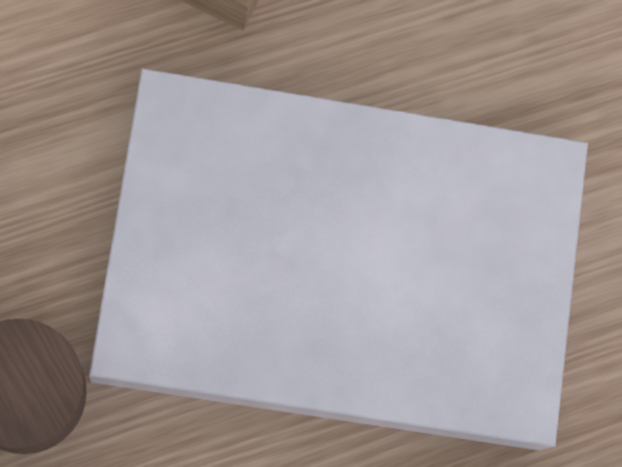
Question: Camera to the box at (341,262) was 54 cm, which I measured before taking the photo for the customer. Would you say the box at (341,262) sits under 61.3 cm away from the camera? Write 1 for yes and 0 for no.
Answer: 1

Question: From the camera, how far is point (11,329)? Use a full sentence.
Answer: The camera sees point (11,329) at a depth of 51.3 cm.

